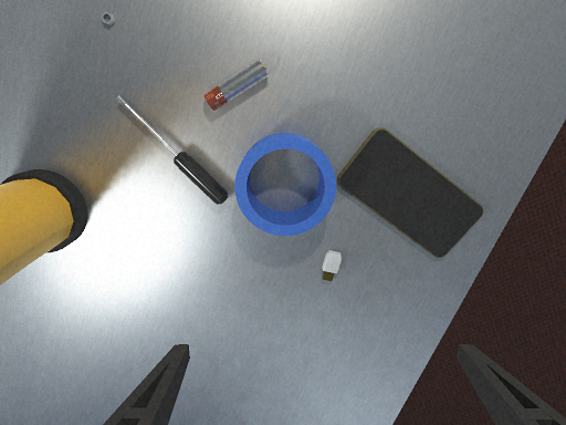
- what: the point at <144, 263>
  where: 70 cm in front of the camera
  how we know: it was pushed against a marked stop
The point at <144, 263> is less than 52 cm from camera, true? no
